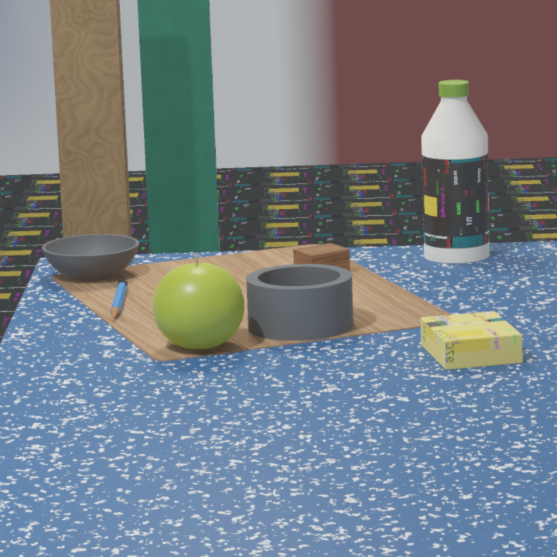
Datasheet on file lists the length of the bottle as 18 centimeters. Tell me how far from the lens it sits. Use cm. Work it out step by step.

Physical size = 18.0 cm (your figure)
Endpoints: (453, 80), (456, 262)
Size in the image = sqrt((456 - 453)^2 + (262 - 80)^2) = 182 px
Focal length: about 2440 px
Distance = focal length * physical size / size in the image = 2440 * 18.0 / 182 = 241.3 cm
